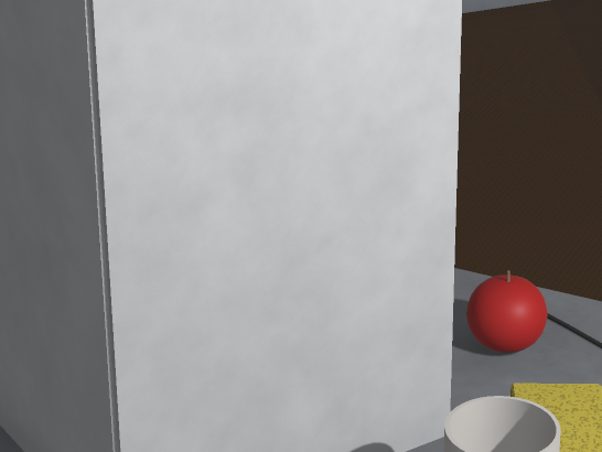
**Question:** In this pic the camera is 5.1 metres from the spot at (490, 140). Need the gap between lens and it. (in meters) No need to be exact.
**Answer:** 5.1 metres

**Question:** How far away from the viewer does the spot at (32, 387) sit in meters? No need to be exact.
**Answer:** 1.9 metres

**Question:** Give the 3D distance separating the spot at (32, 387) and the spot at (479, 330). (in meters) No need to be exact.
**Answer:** 0.5 metres

